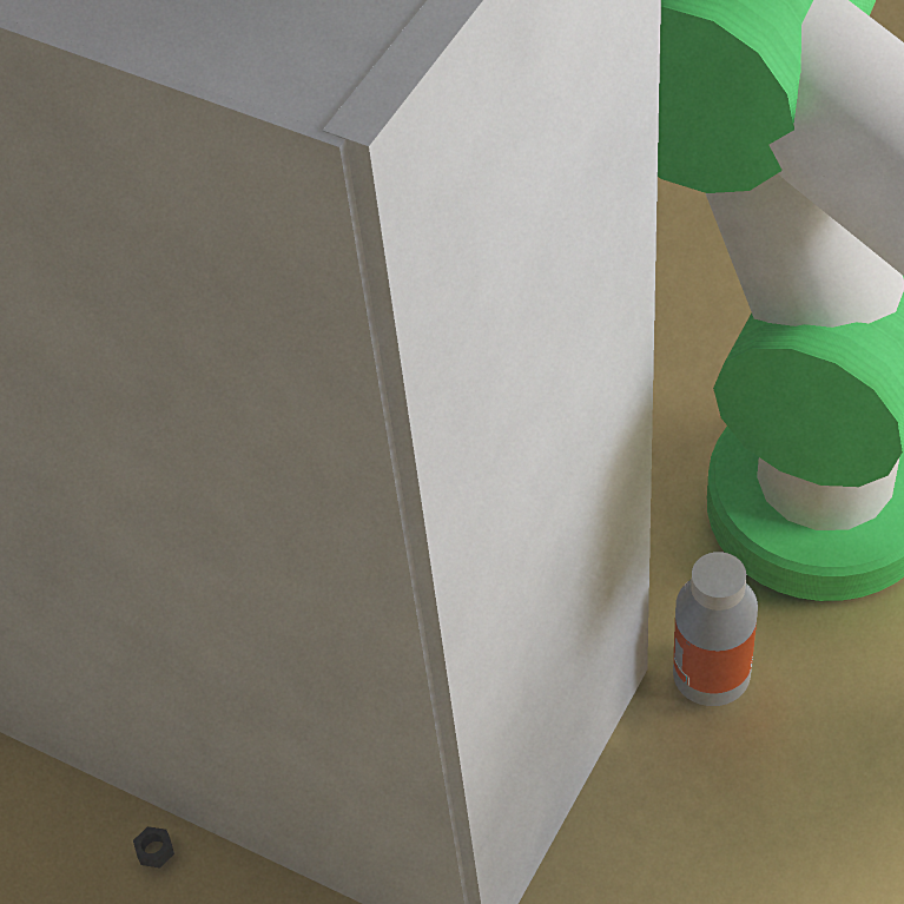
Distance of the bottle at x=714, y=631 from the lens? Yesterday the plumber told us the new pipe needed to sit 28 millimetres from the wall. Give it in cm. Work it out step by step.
Physical size ≈ 4.5 cm
Endpoints: (674, 626), (754, 630)
Size in pixels = √((754 - 674)² + (630 - 626)²) = 80 px
Focal length ≈ 1930 px
Distance = focal length × physical size / size in pixels = 1930 × 4.5 / 80 = 108.6 cm
